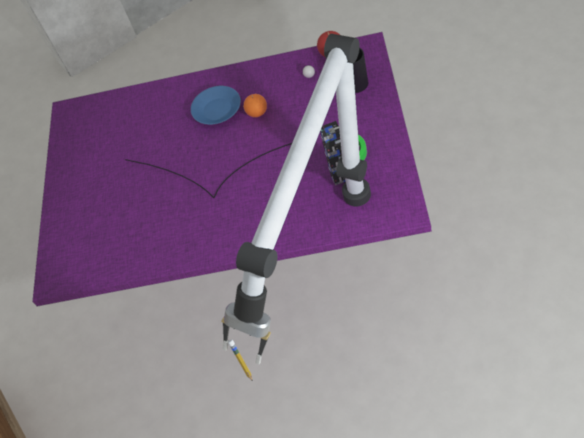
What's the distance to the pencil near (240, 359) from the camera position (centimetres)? ~158 centimeters.
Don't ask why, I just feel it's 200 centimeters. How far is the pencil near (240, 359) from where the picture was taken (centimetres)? ~158 centimeters.
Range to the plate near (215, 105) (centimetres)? ~224 centimeters.
